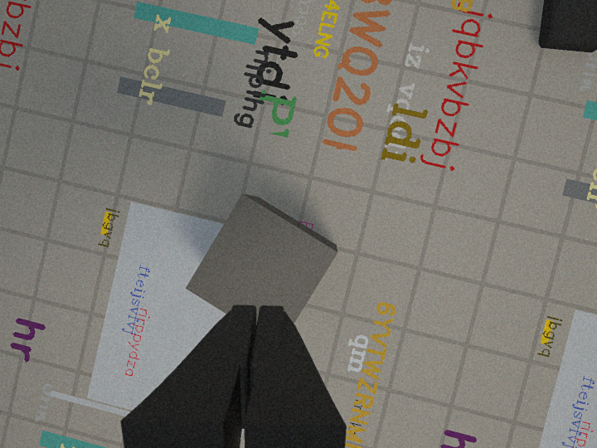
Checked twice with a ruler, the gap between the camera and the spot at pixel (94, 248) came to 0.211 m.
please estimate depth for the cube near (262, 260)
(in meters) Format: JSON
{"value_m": 0.168}

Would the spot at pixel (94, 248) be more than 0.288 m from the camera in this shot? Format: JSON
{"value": false}

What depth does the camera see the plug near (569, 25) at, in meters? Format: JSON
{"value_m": 0.185}

